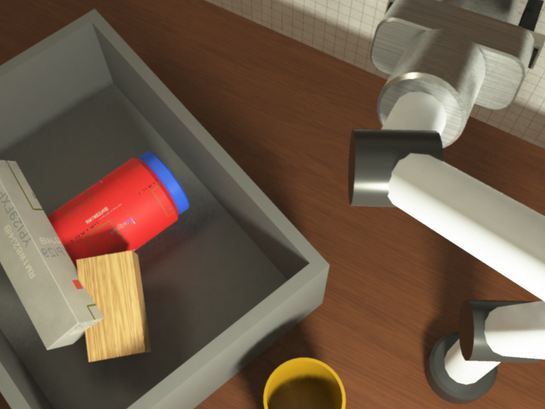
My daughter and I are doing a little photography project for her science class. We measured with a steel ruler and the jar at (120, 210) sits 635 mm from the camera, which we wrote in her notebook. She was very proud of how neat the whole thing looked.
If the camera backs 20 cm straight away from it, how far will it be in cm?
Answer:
83.5 cm
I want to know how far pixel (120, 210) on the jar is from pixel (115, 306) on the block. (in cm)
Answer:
9.2 cm
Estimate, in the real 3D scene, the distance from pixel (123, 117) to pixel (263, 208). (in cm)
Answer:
23.9 cm
